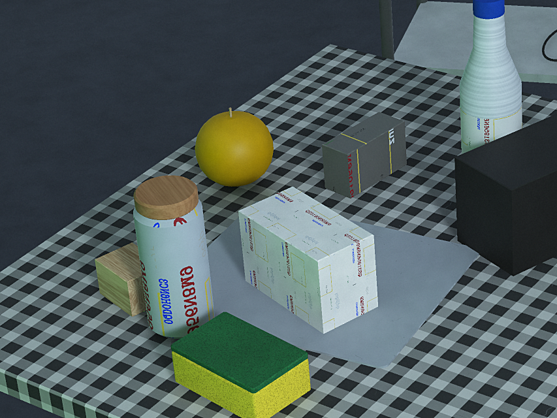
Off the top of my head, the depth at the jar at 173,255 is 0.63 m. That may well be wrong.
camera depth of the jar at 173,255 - 1.69 m
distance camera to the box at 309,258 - 1.7 m
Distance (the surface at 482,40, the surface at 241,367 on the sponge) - 0.41 m
